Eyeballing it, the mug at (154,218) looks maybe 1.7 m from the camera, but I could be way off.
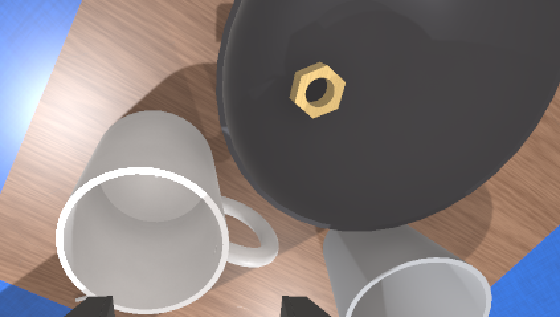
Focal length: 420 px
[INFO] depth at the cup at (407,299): 0.3 m.
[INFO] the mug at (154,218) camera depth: 0.27 m.
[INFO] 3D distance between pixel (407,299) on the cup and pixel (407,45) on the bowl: 0.16 m.
